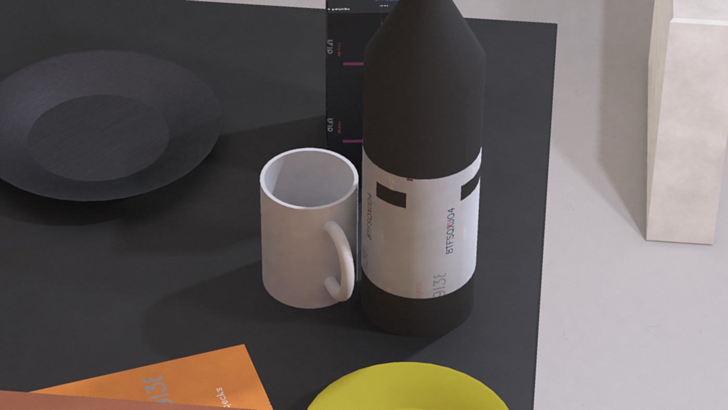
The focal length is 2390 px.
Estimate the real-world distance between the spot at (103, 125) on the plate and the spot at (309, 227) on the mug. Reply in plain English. ~0.3m
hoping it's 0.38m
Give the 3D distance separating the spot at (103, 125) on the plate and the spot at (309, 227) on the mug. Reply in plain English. roughly 0.3m
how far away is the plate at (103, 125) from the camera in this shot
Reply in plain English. Approximately 2.03m.
